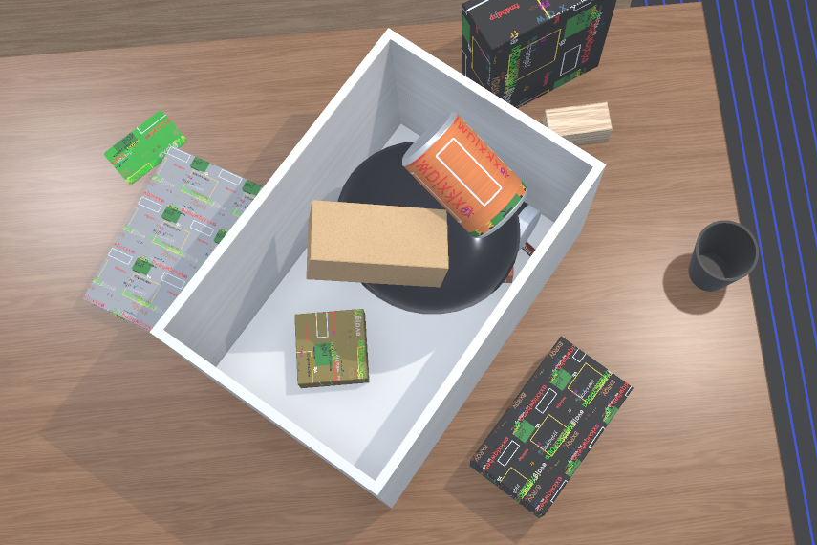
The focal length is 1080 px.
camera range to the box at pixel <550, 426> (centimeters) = 112.8
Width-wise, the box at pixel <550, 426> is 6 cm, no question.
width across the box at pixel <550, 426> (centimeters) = 6
